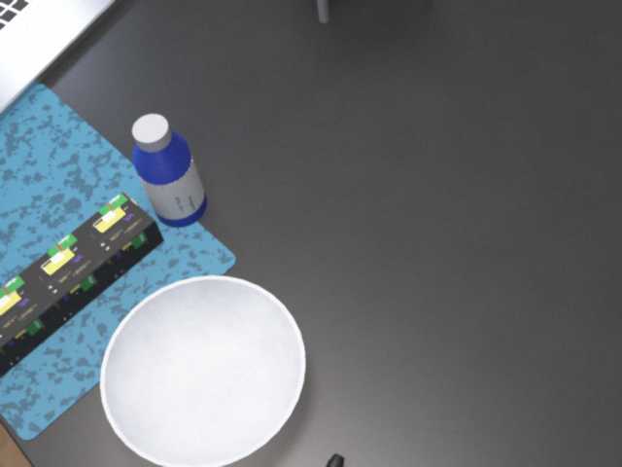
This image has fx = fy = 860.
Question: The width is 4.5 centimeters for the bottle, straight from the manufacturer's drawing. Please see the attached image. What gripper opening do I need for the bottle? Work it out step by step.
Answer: Actual size ~ 4.5 cm (from the question)
So the width is 4.5 cm.
